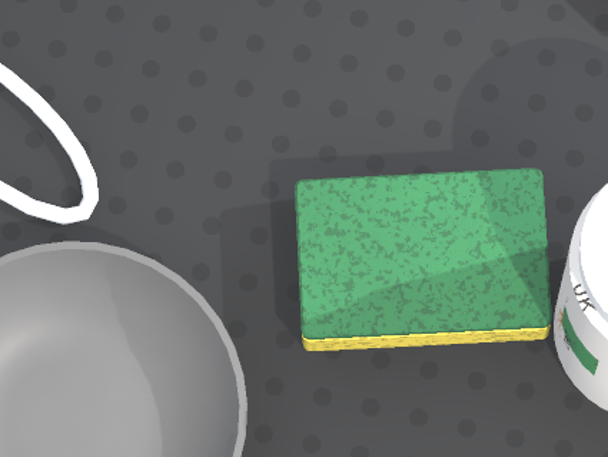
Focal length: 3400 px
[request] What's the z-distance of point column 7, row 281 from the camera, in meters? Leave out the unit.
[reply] 1.3
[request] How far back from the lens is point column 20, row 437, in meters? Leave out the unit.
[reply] 1.3
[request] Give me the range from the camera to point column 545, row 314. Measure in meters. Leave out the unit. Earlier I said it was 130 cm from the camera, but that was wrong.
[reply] 1.28
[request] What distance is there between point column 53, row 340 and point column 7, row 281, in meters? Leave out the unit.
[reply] 0.03
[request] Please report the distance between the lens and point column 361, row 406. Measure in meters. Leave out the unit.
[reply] 1.31
